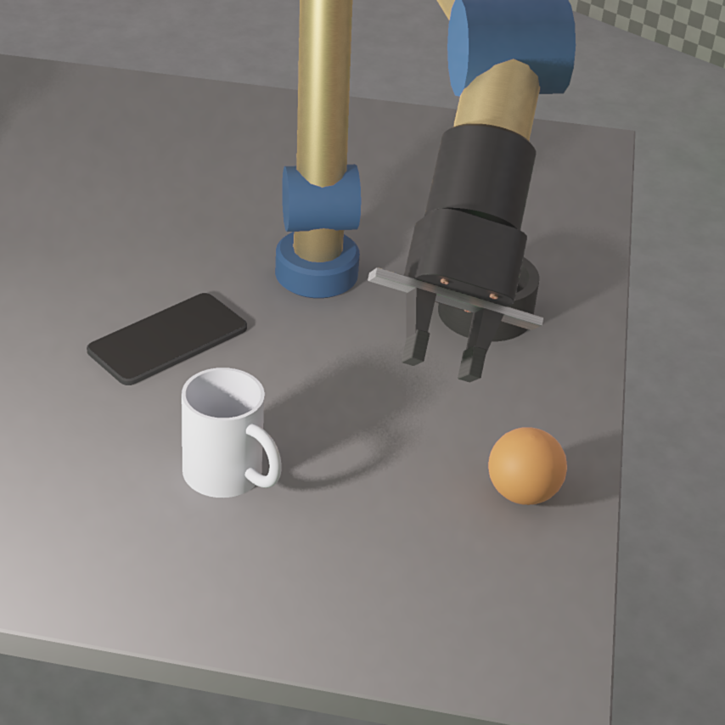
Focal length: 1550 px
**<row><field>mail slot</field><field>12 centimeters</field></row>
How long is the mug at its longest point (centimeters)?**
Looks like 11 centimeters.

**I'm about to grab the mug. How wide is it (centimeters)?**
About 7 centimeters.

